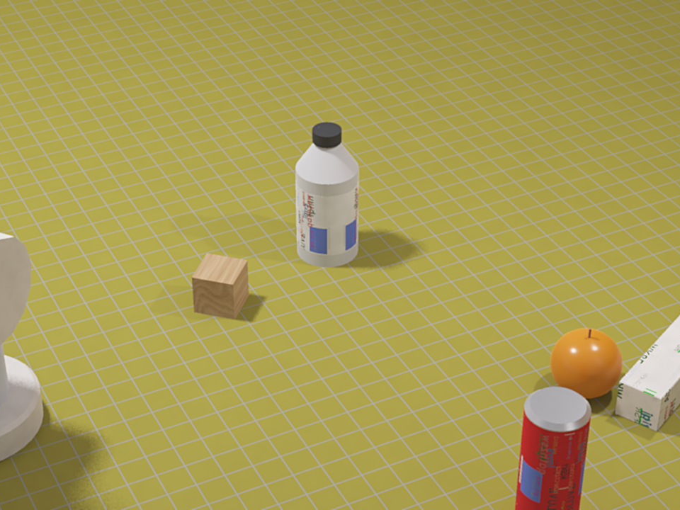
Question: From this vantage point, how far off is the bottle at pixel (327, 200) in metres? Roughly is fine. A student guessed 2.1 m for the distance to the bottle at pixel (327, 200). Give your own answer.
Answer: 1.6 m

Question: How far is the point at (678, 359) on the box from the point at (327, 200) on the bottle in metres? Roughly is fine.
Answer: 0.4 m

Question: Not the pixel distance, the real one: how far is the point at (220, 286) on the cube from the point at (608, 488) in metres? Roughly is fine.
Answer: 0.4 m

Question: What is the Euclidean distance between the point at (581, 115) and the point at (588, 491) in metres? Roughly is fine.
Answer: 0.7 m

